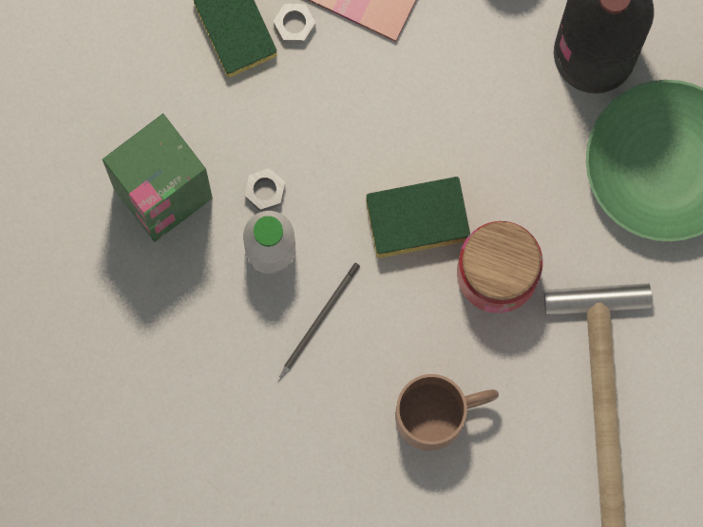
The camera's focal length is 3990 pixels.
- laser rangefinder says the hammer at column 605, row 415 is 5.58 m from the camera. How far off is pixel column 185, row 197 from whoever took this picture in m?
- Approx. 5.46 m.
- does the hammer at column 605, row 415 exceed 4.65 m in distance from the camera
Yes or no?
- Yes.
